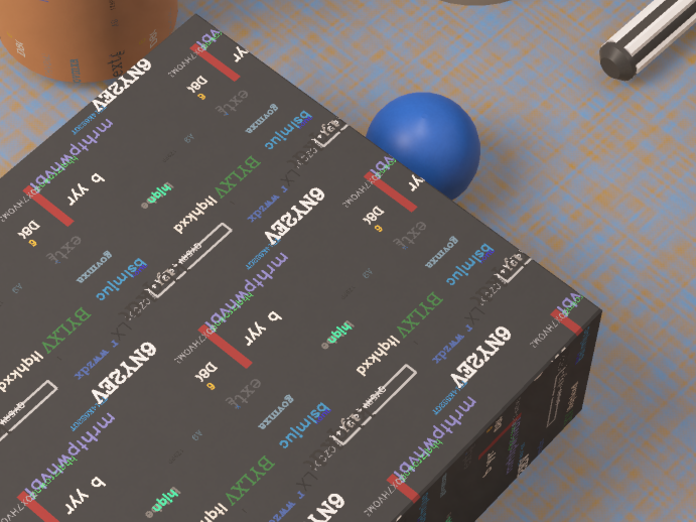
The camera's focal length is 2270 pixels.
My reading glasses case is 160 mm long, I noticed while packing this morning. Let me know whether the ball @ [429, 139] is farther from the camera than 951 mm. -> no
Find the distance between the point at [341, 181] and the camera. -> 668 mm
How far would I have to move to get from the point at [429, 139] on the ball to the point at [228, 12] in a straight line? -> 108 mm
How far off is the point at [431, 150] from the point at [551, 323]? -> 88 mm
